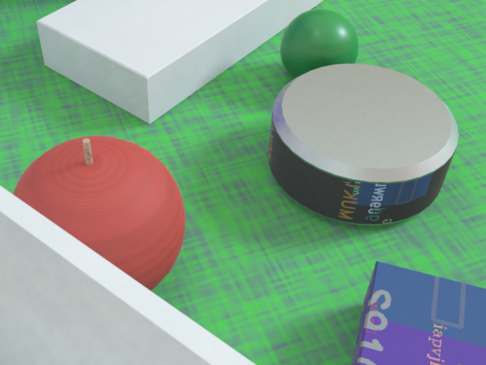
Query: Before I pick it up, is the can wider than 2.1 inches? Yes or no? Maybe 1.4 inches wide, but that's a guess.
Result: Yes
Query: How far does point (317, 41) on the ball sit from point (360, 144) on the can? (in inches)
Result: A string stretched from point (360, 144) on the can to point (317, 41) on the ball would measure 3.2 inches.
